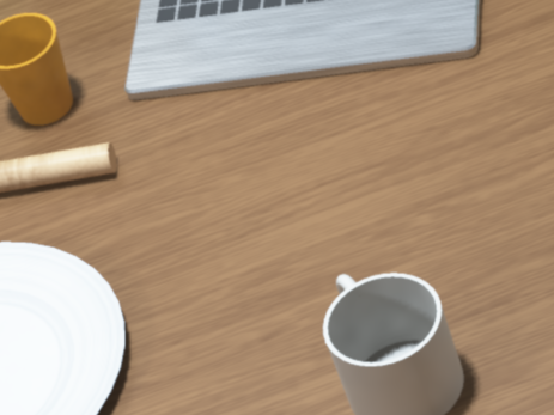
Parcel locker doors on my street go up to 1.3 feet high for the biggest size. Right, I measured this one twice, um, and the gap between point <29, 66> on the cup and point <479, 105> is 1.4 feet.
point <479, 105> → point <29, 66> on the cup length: 1.4 feet
